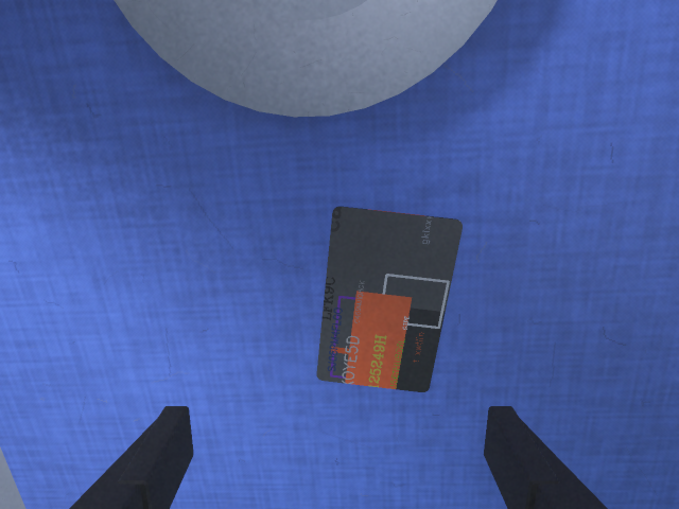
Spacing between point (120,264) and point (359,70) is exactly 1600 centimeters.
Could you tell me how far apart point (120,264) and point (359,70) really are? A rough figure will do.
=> About 13 centimeters, going by the photo. Is 1600 centimeters a typo?
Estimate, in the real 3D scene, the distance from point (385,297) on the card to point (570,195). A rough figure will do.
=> 9 centimeters.
